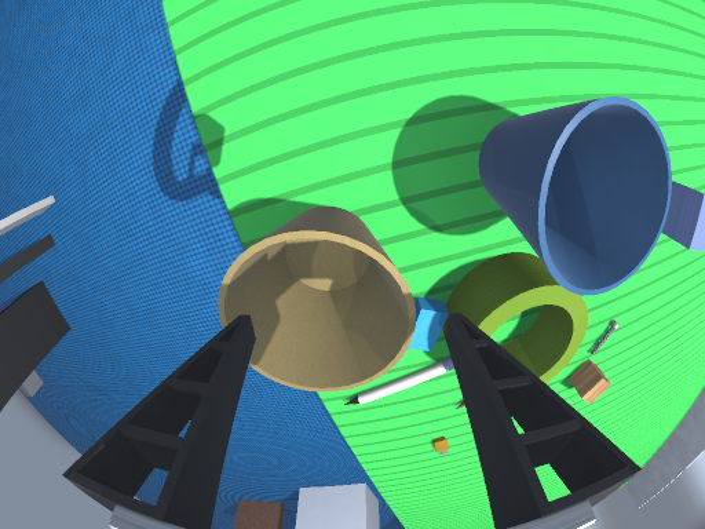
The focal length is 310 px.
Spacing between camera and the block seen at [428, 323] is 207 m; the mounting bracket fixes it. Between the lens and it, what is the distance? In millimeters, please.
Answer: That 207 m doesn't fit this picture. I'd estimate 207 millimeters.
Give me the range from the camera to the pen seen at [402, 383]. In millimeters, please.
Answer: 246 millimeters
